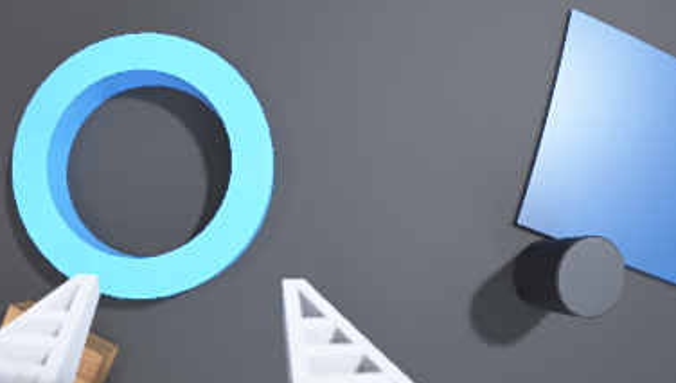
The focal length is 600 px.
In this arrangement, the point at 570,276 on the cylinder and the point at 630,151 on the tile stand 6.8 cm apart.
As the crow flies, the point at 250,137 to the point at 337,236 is 4.4 cm.
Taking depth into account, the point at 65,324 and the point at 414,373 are 14.3 cm apart.
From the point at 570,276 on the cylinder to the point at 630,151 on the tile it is 6.8 cm.
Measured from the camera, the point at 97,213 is 18.9 cm away.
